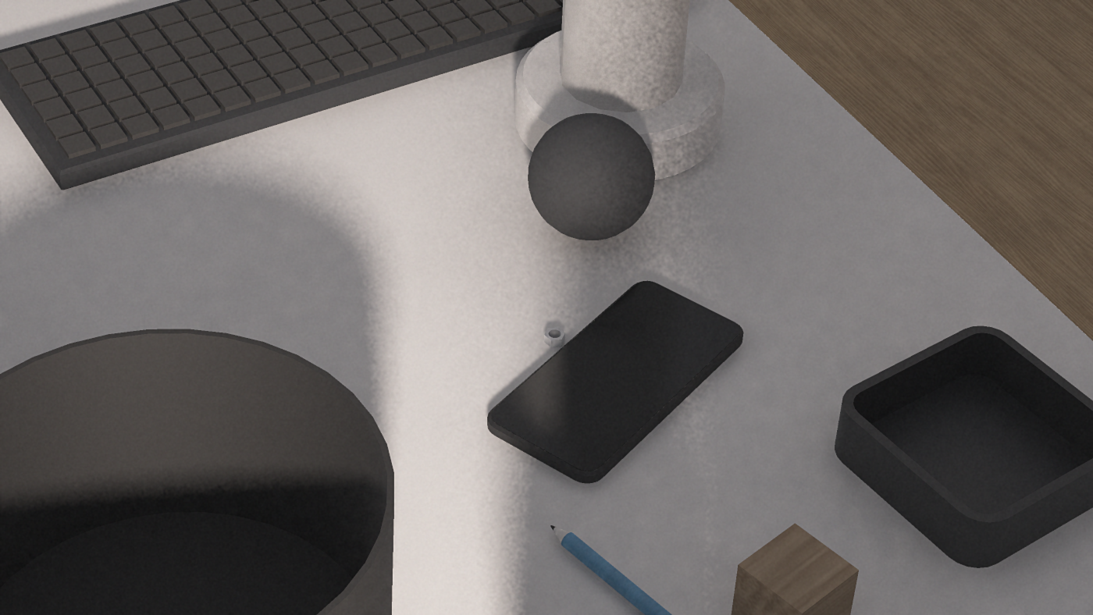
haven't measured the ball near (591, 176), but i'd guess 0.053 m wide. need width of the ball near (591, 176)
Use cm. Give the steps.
Depth ≈ 118.2 cm
Opposite edges: (528, 176), (654, 176)
Apparent size = 654 − 528 = 126 px
Focal length ≈ 2200 px
Physical size = depth × apparent size / focal length = 118.2 × 126 / 2200 = 6.8 cm
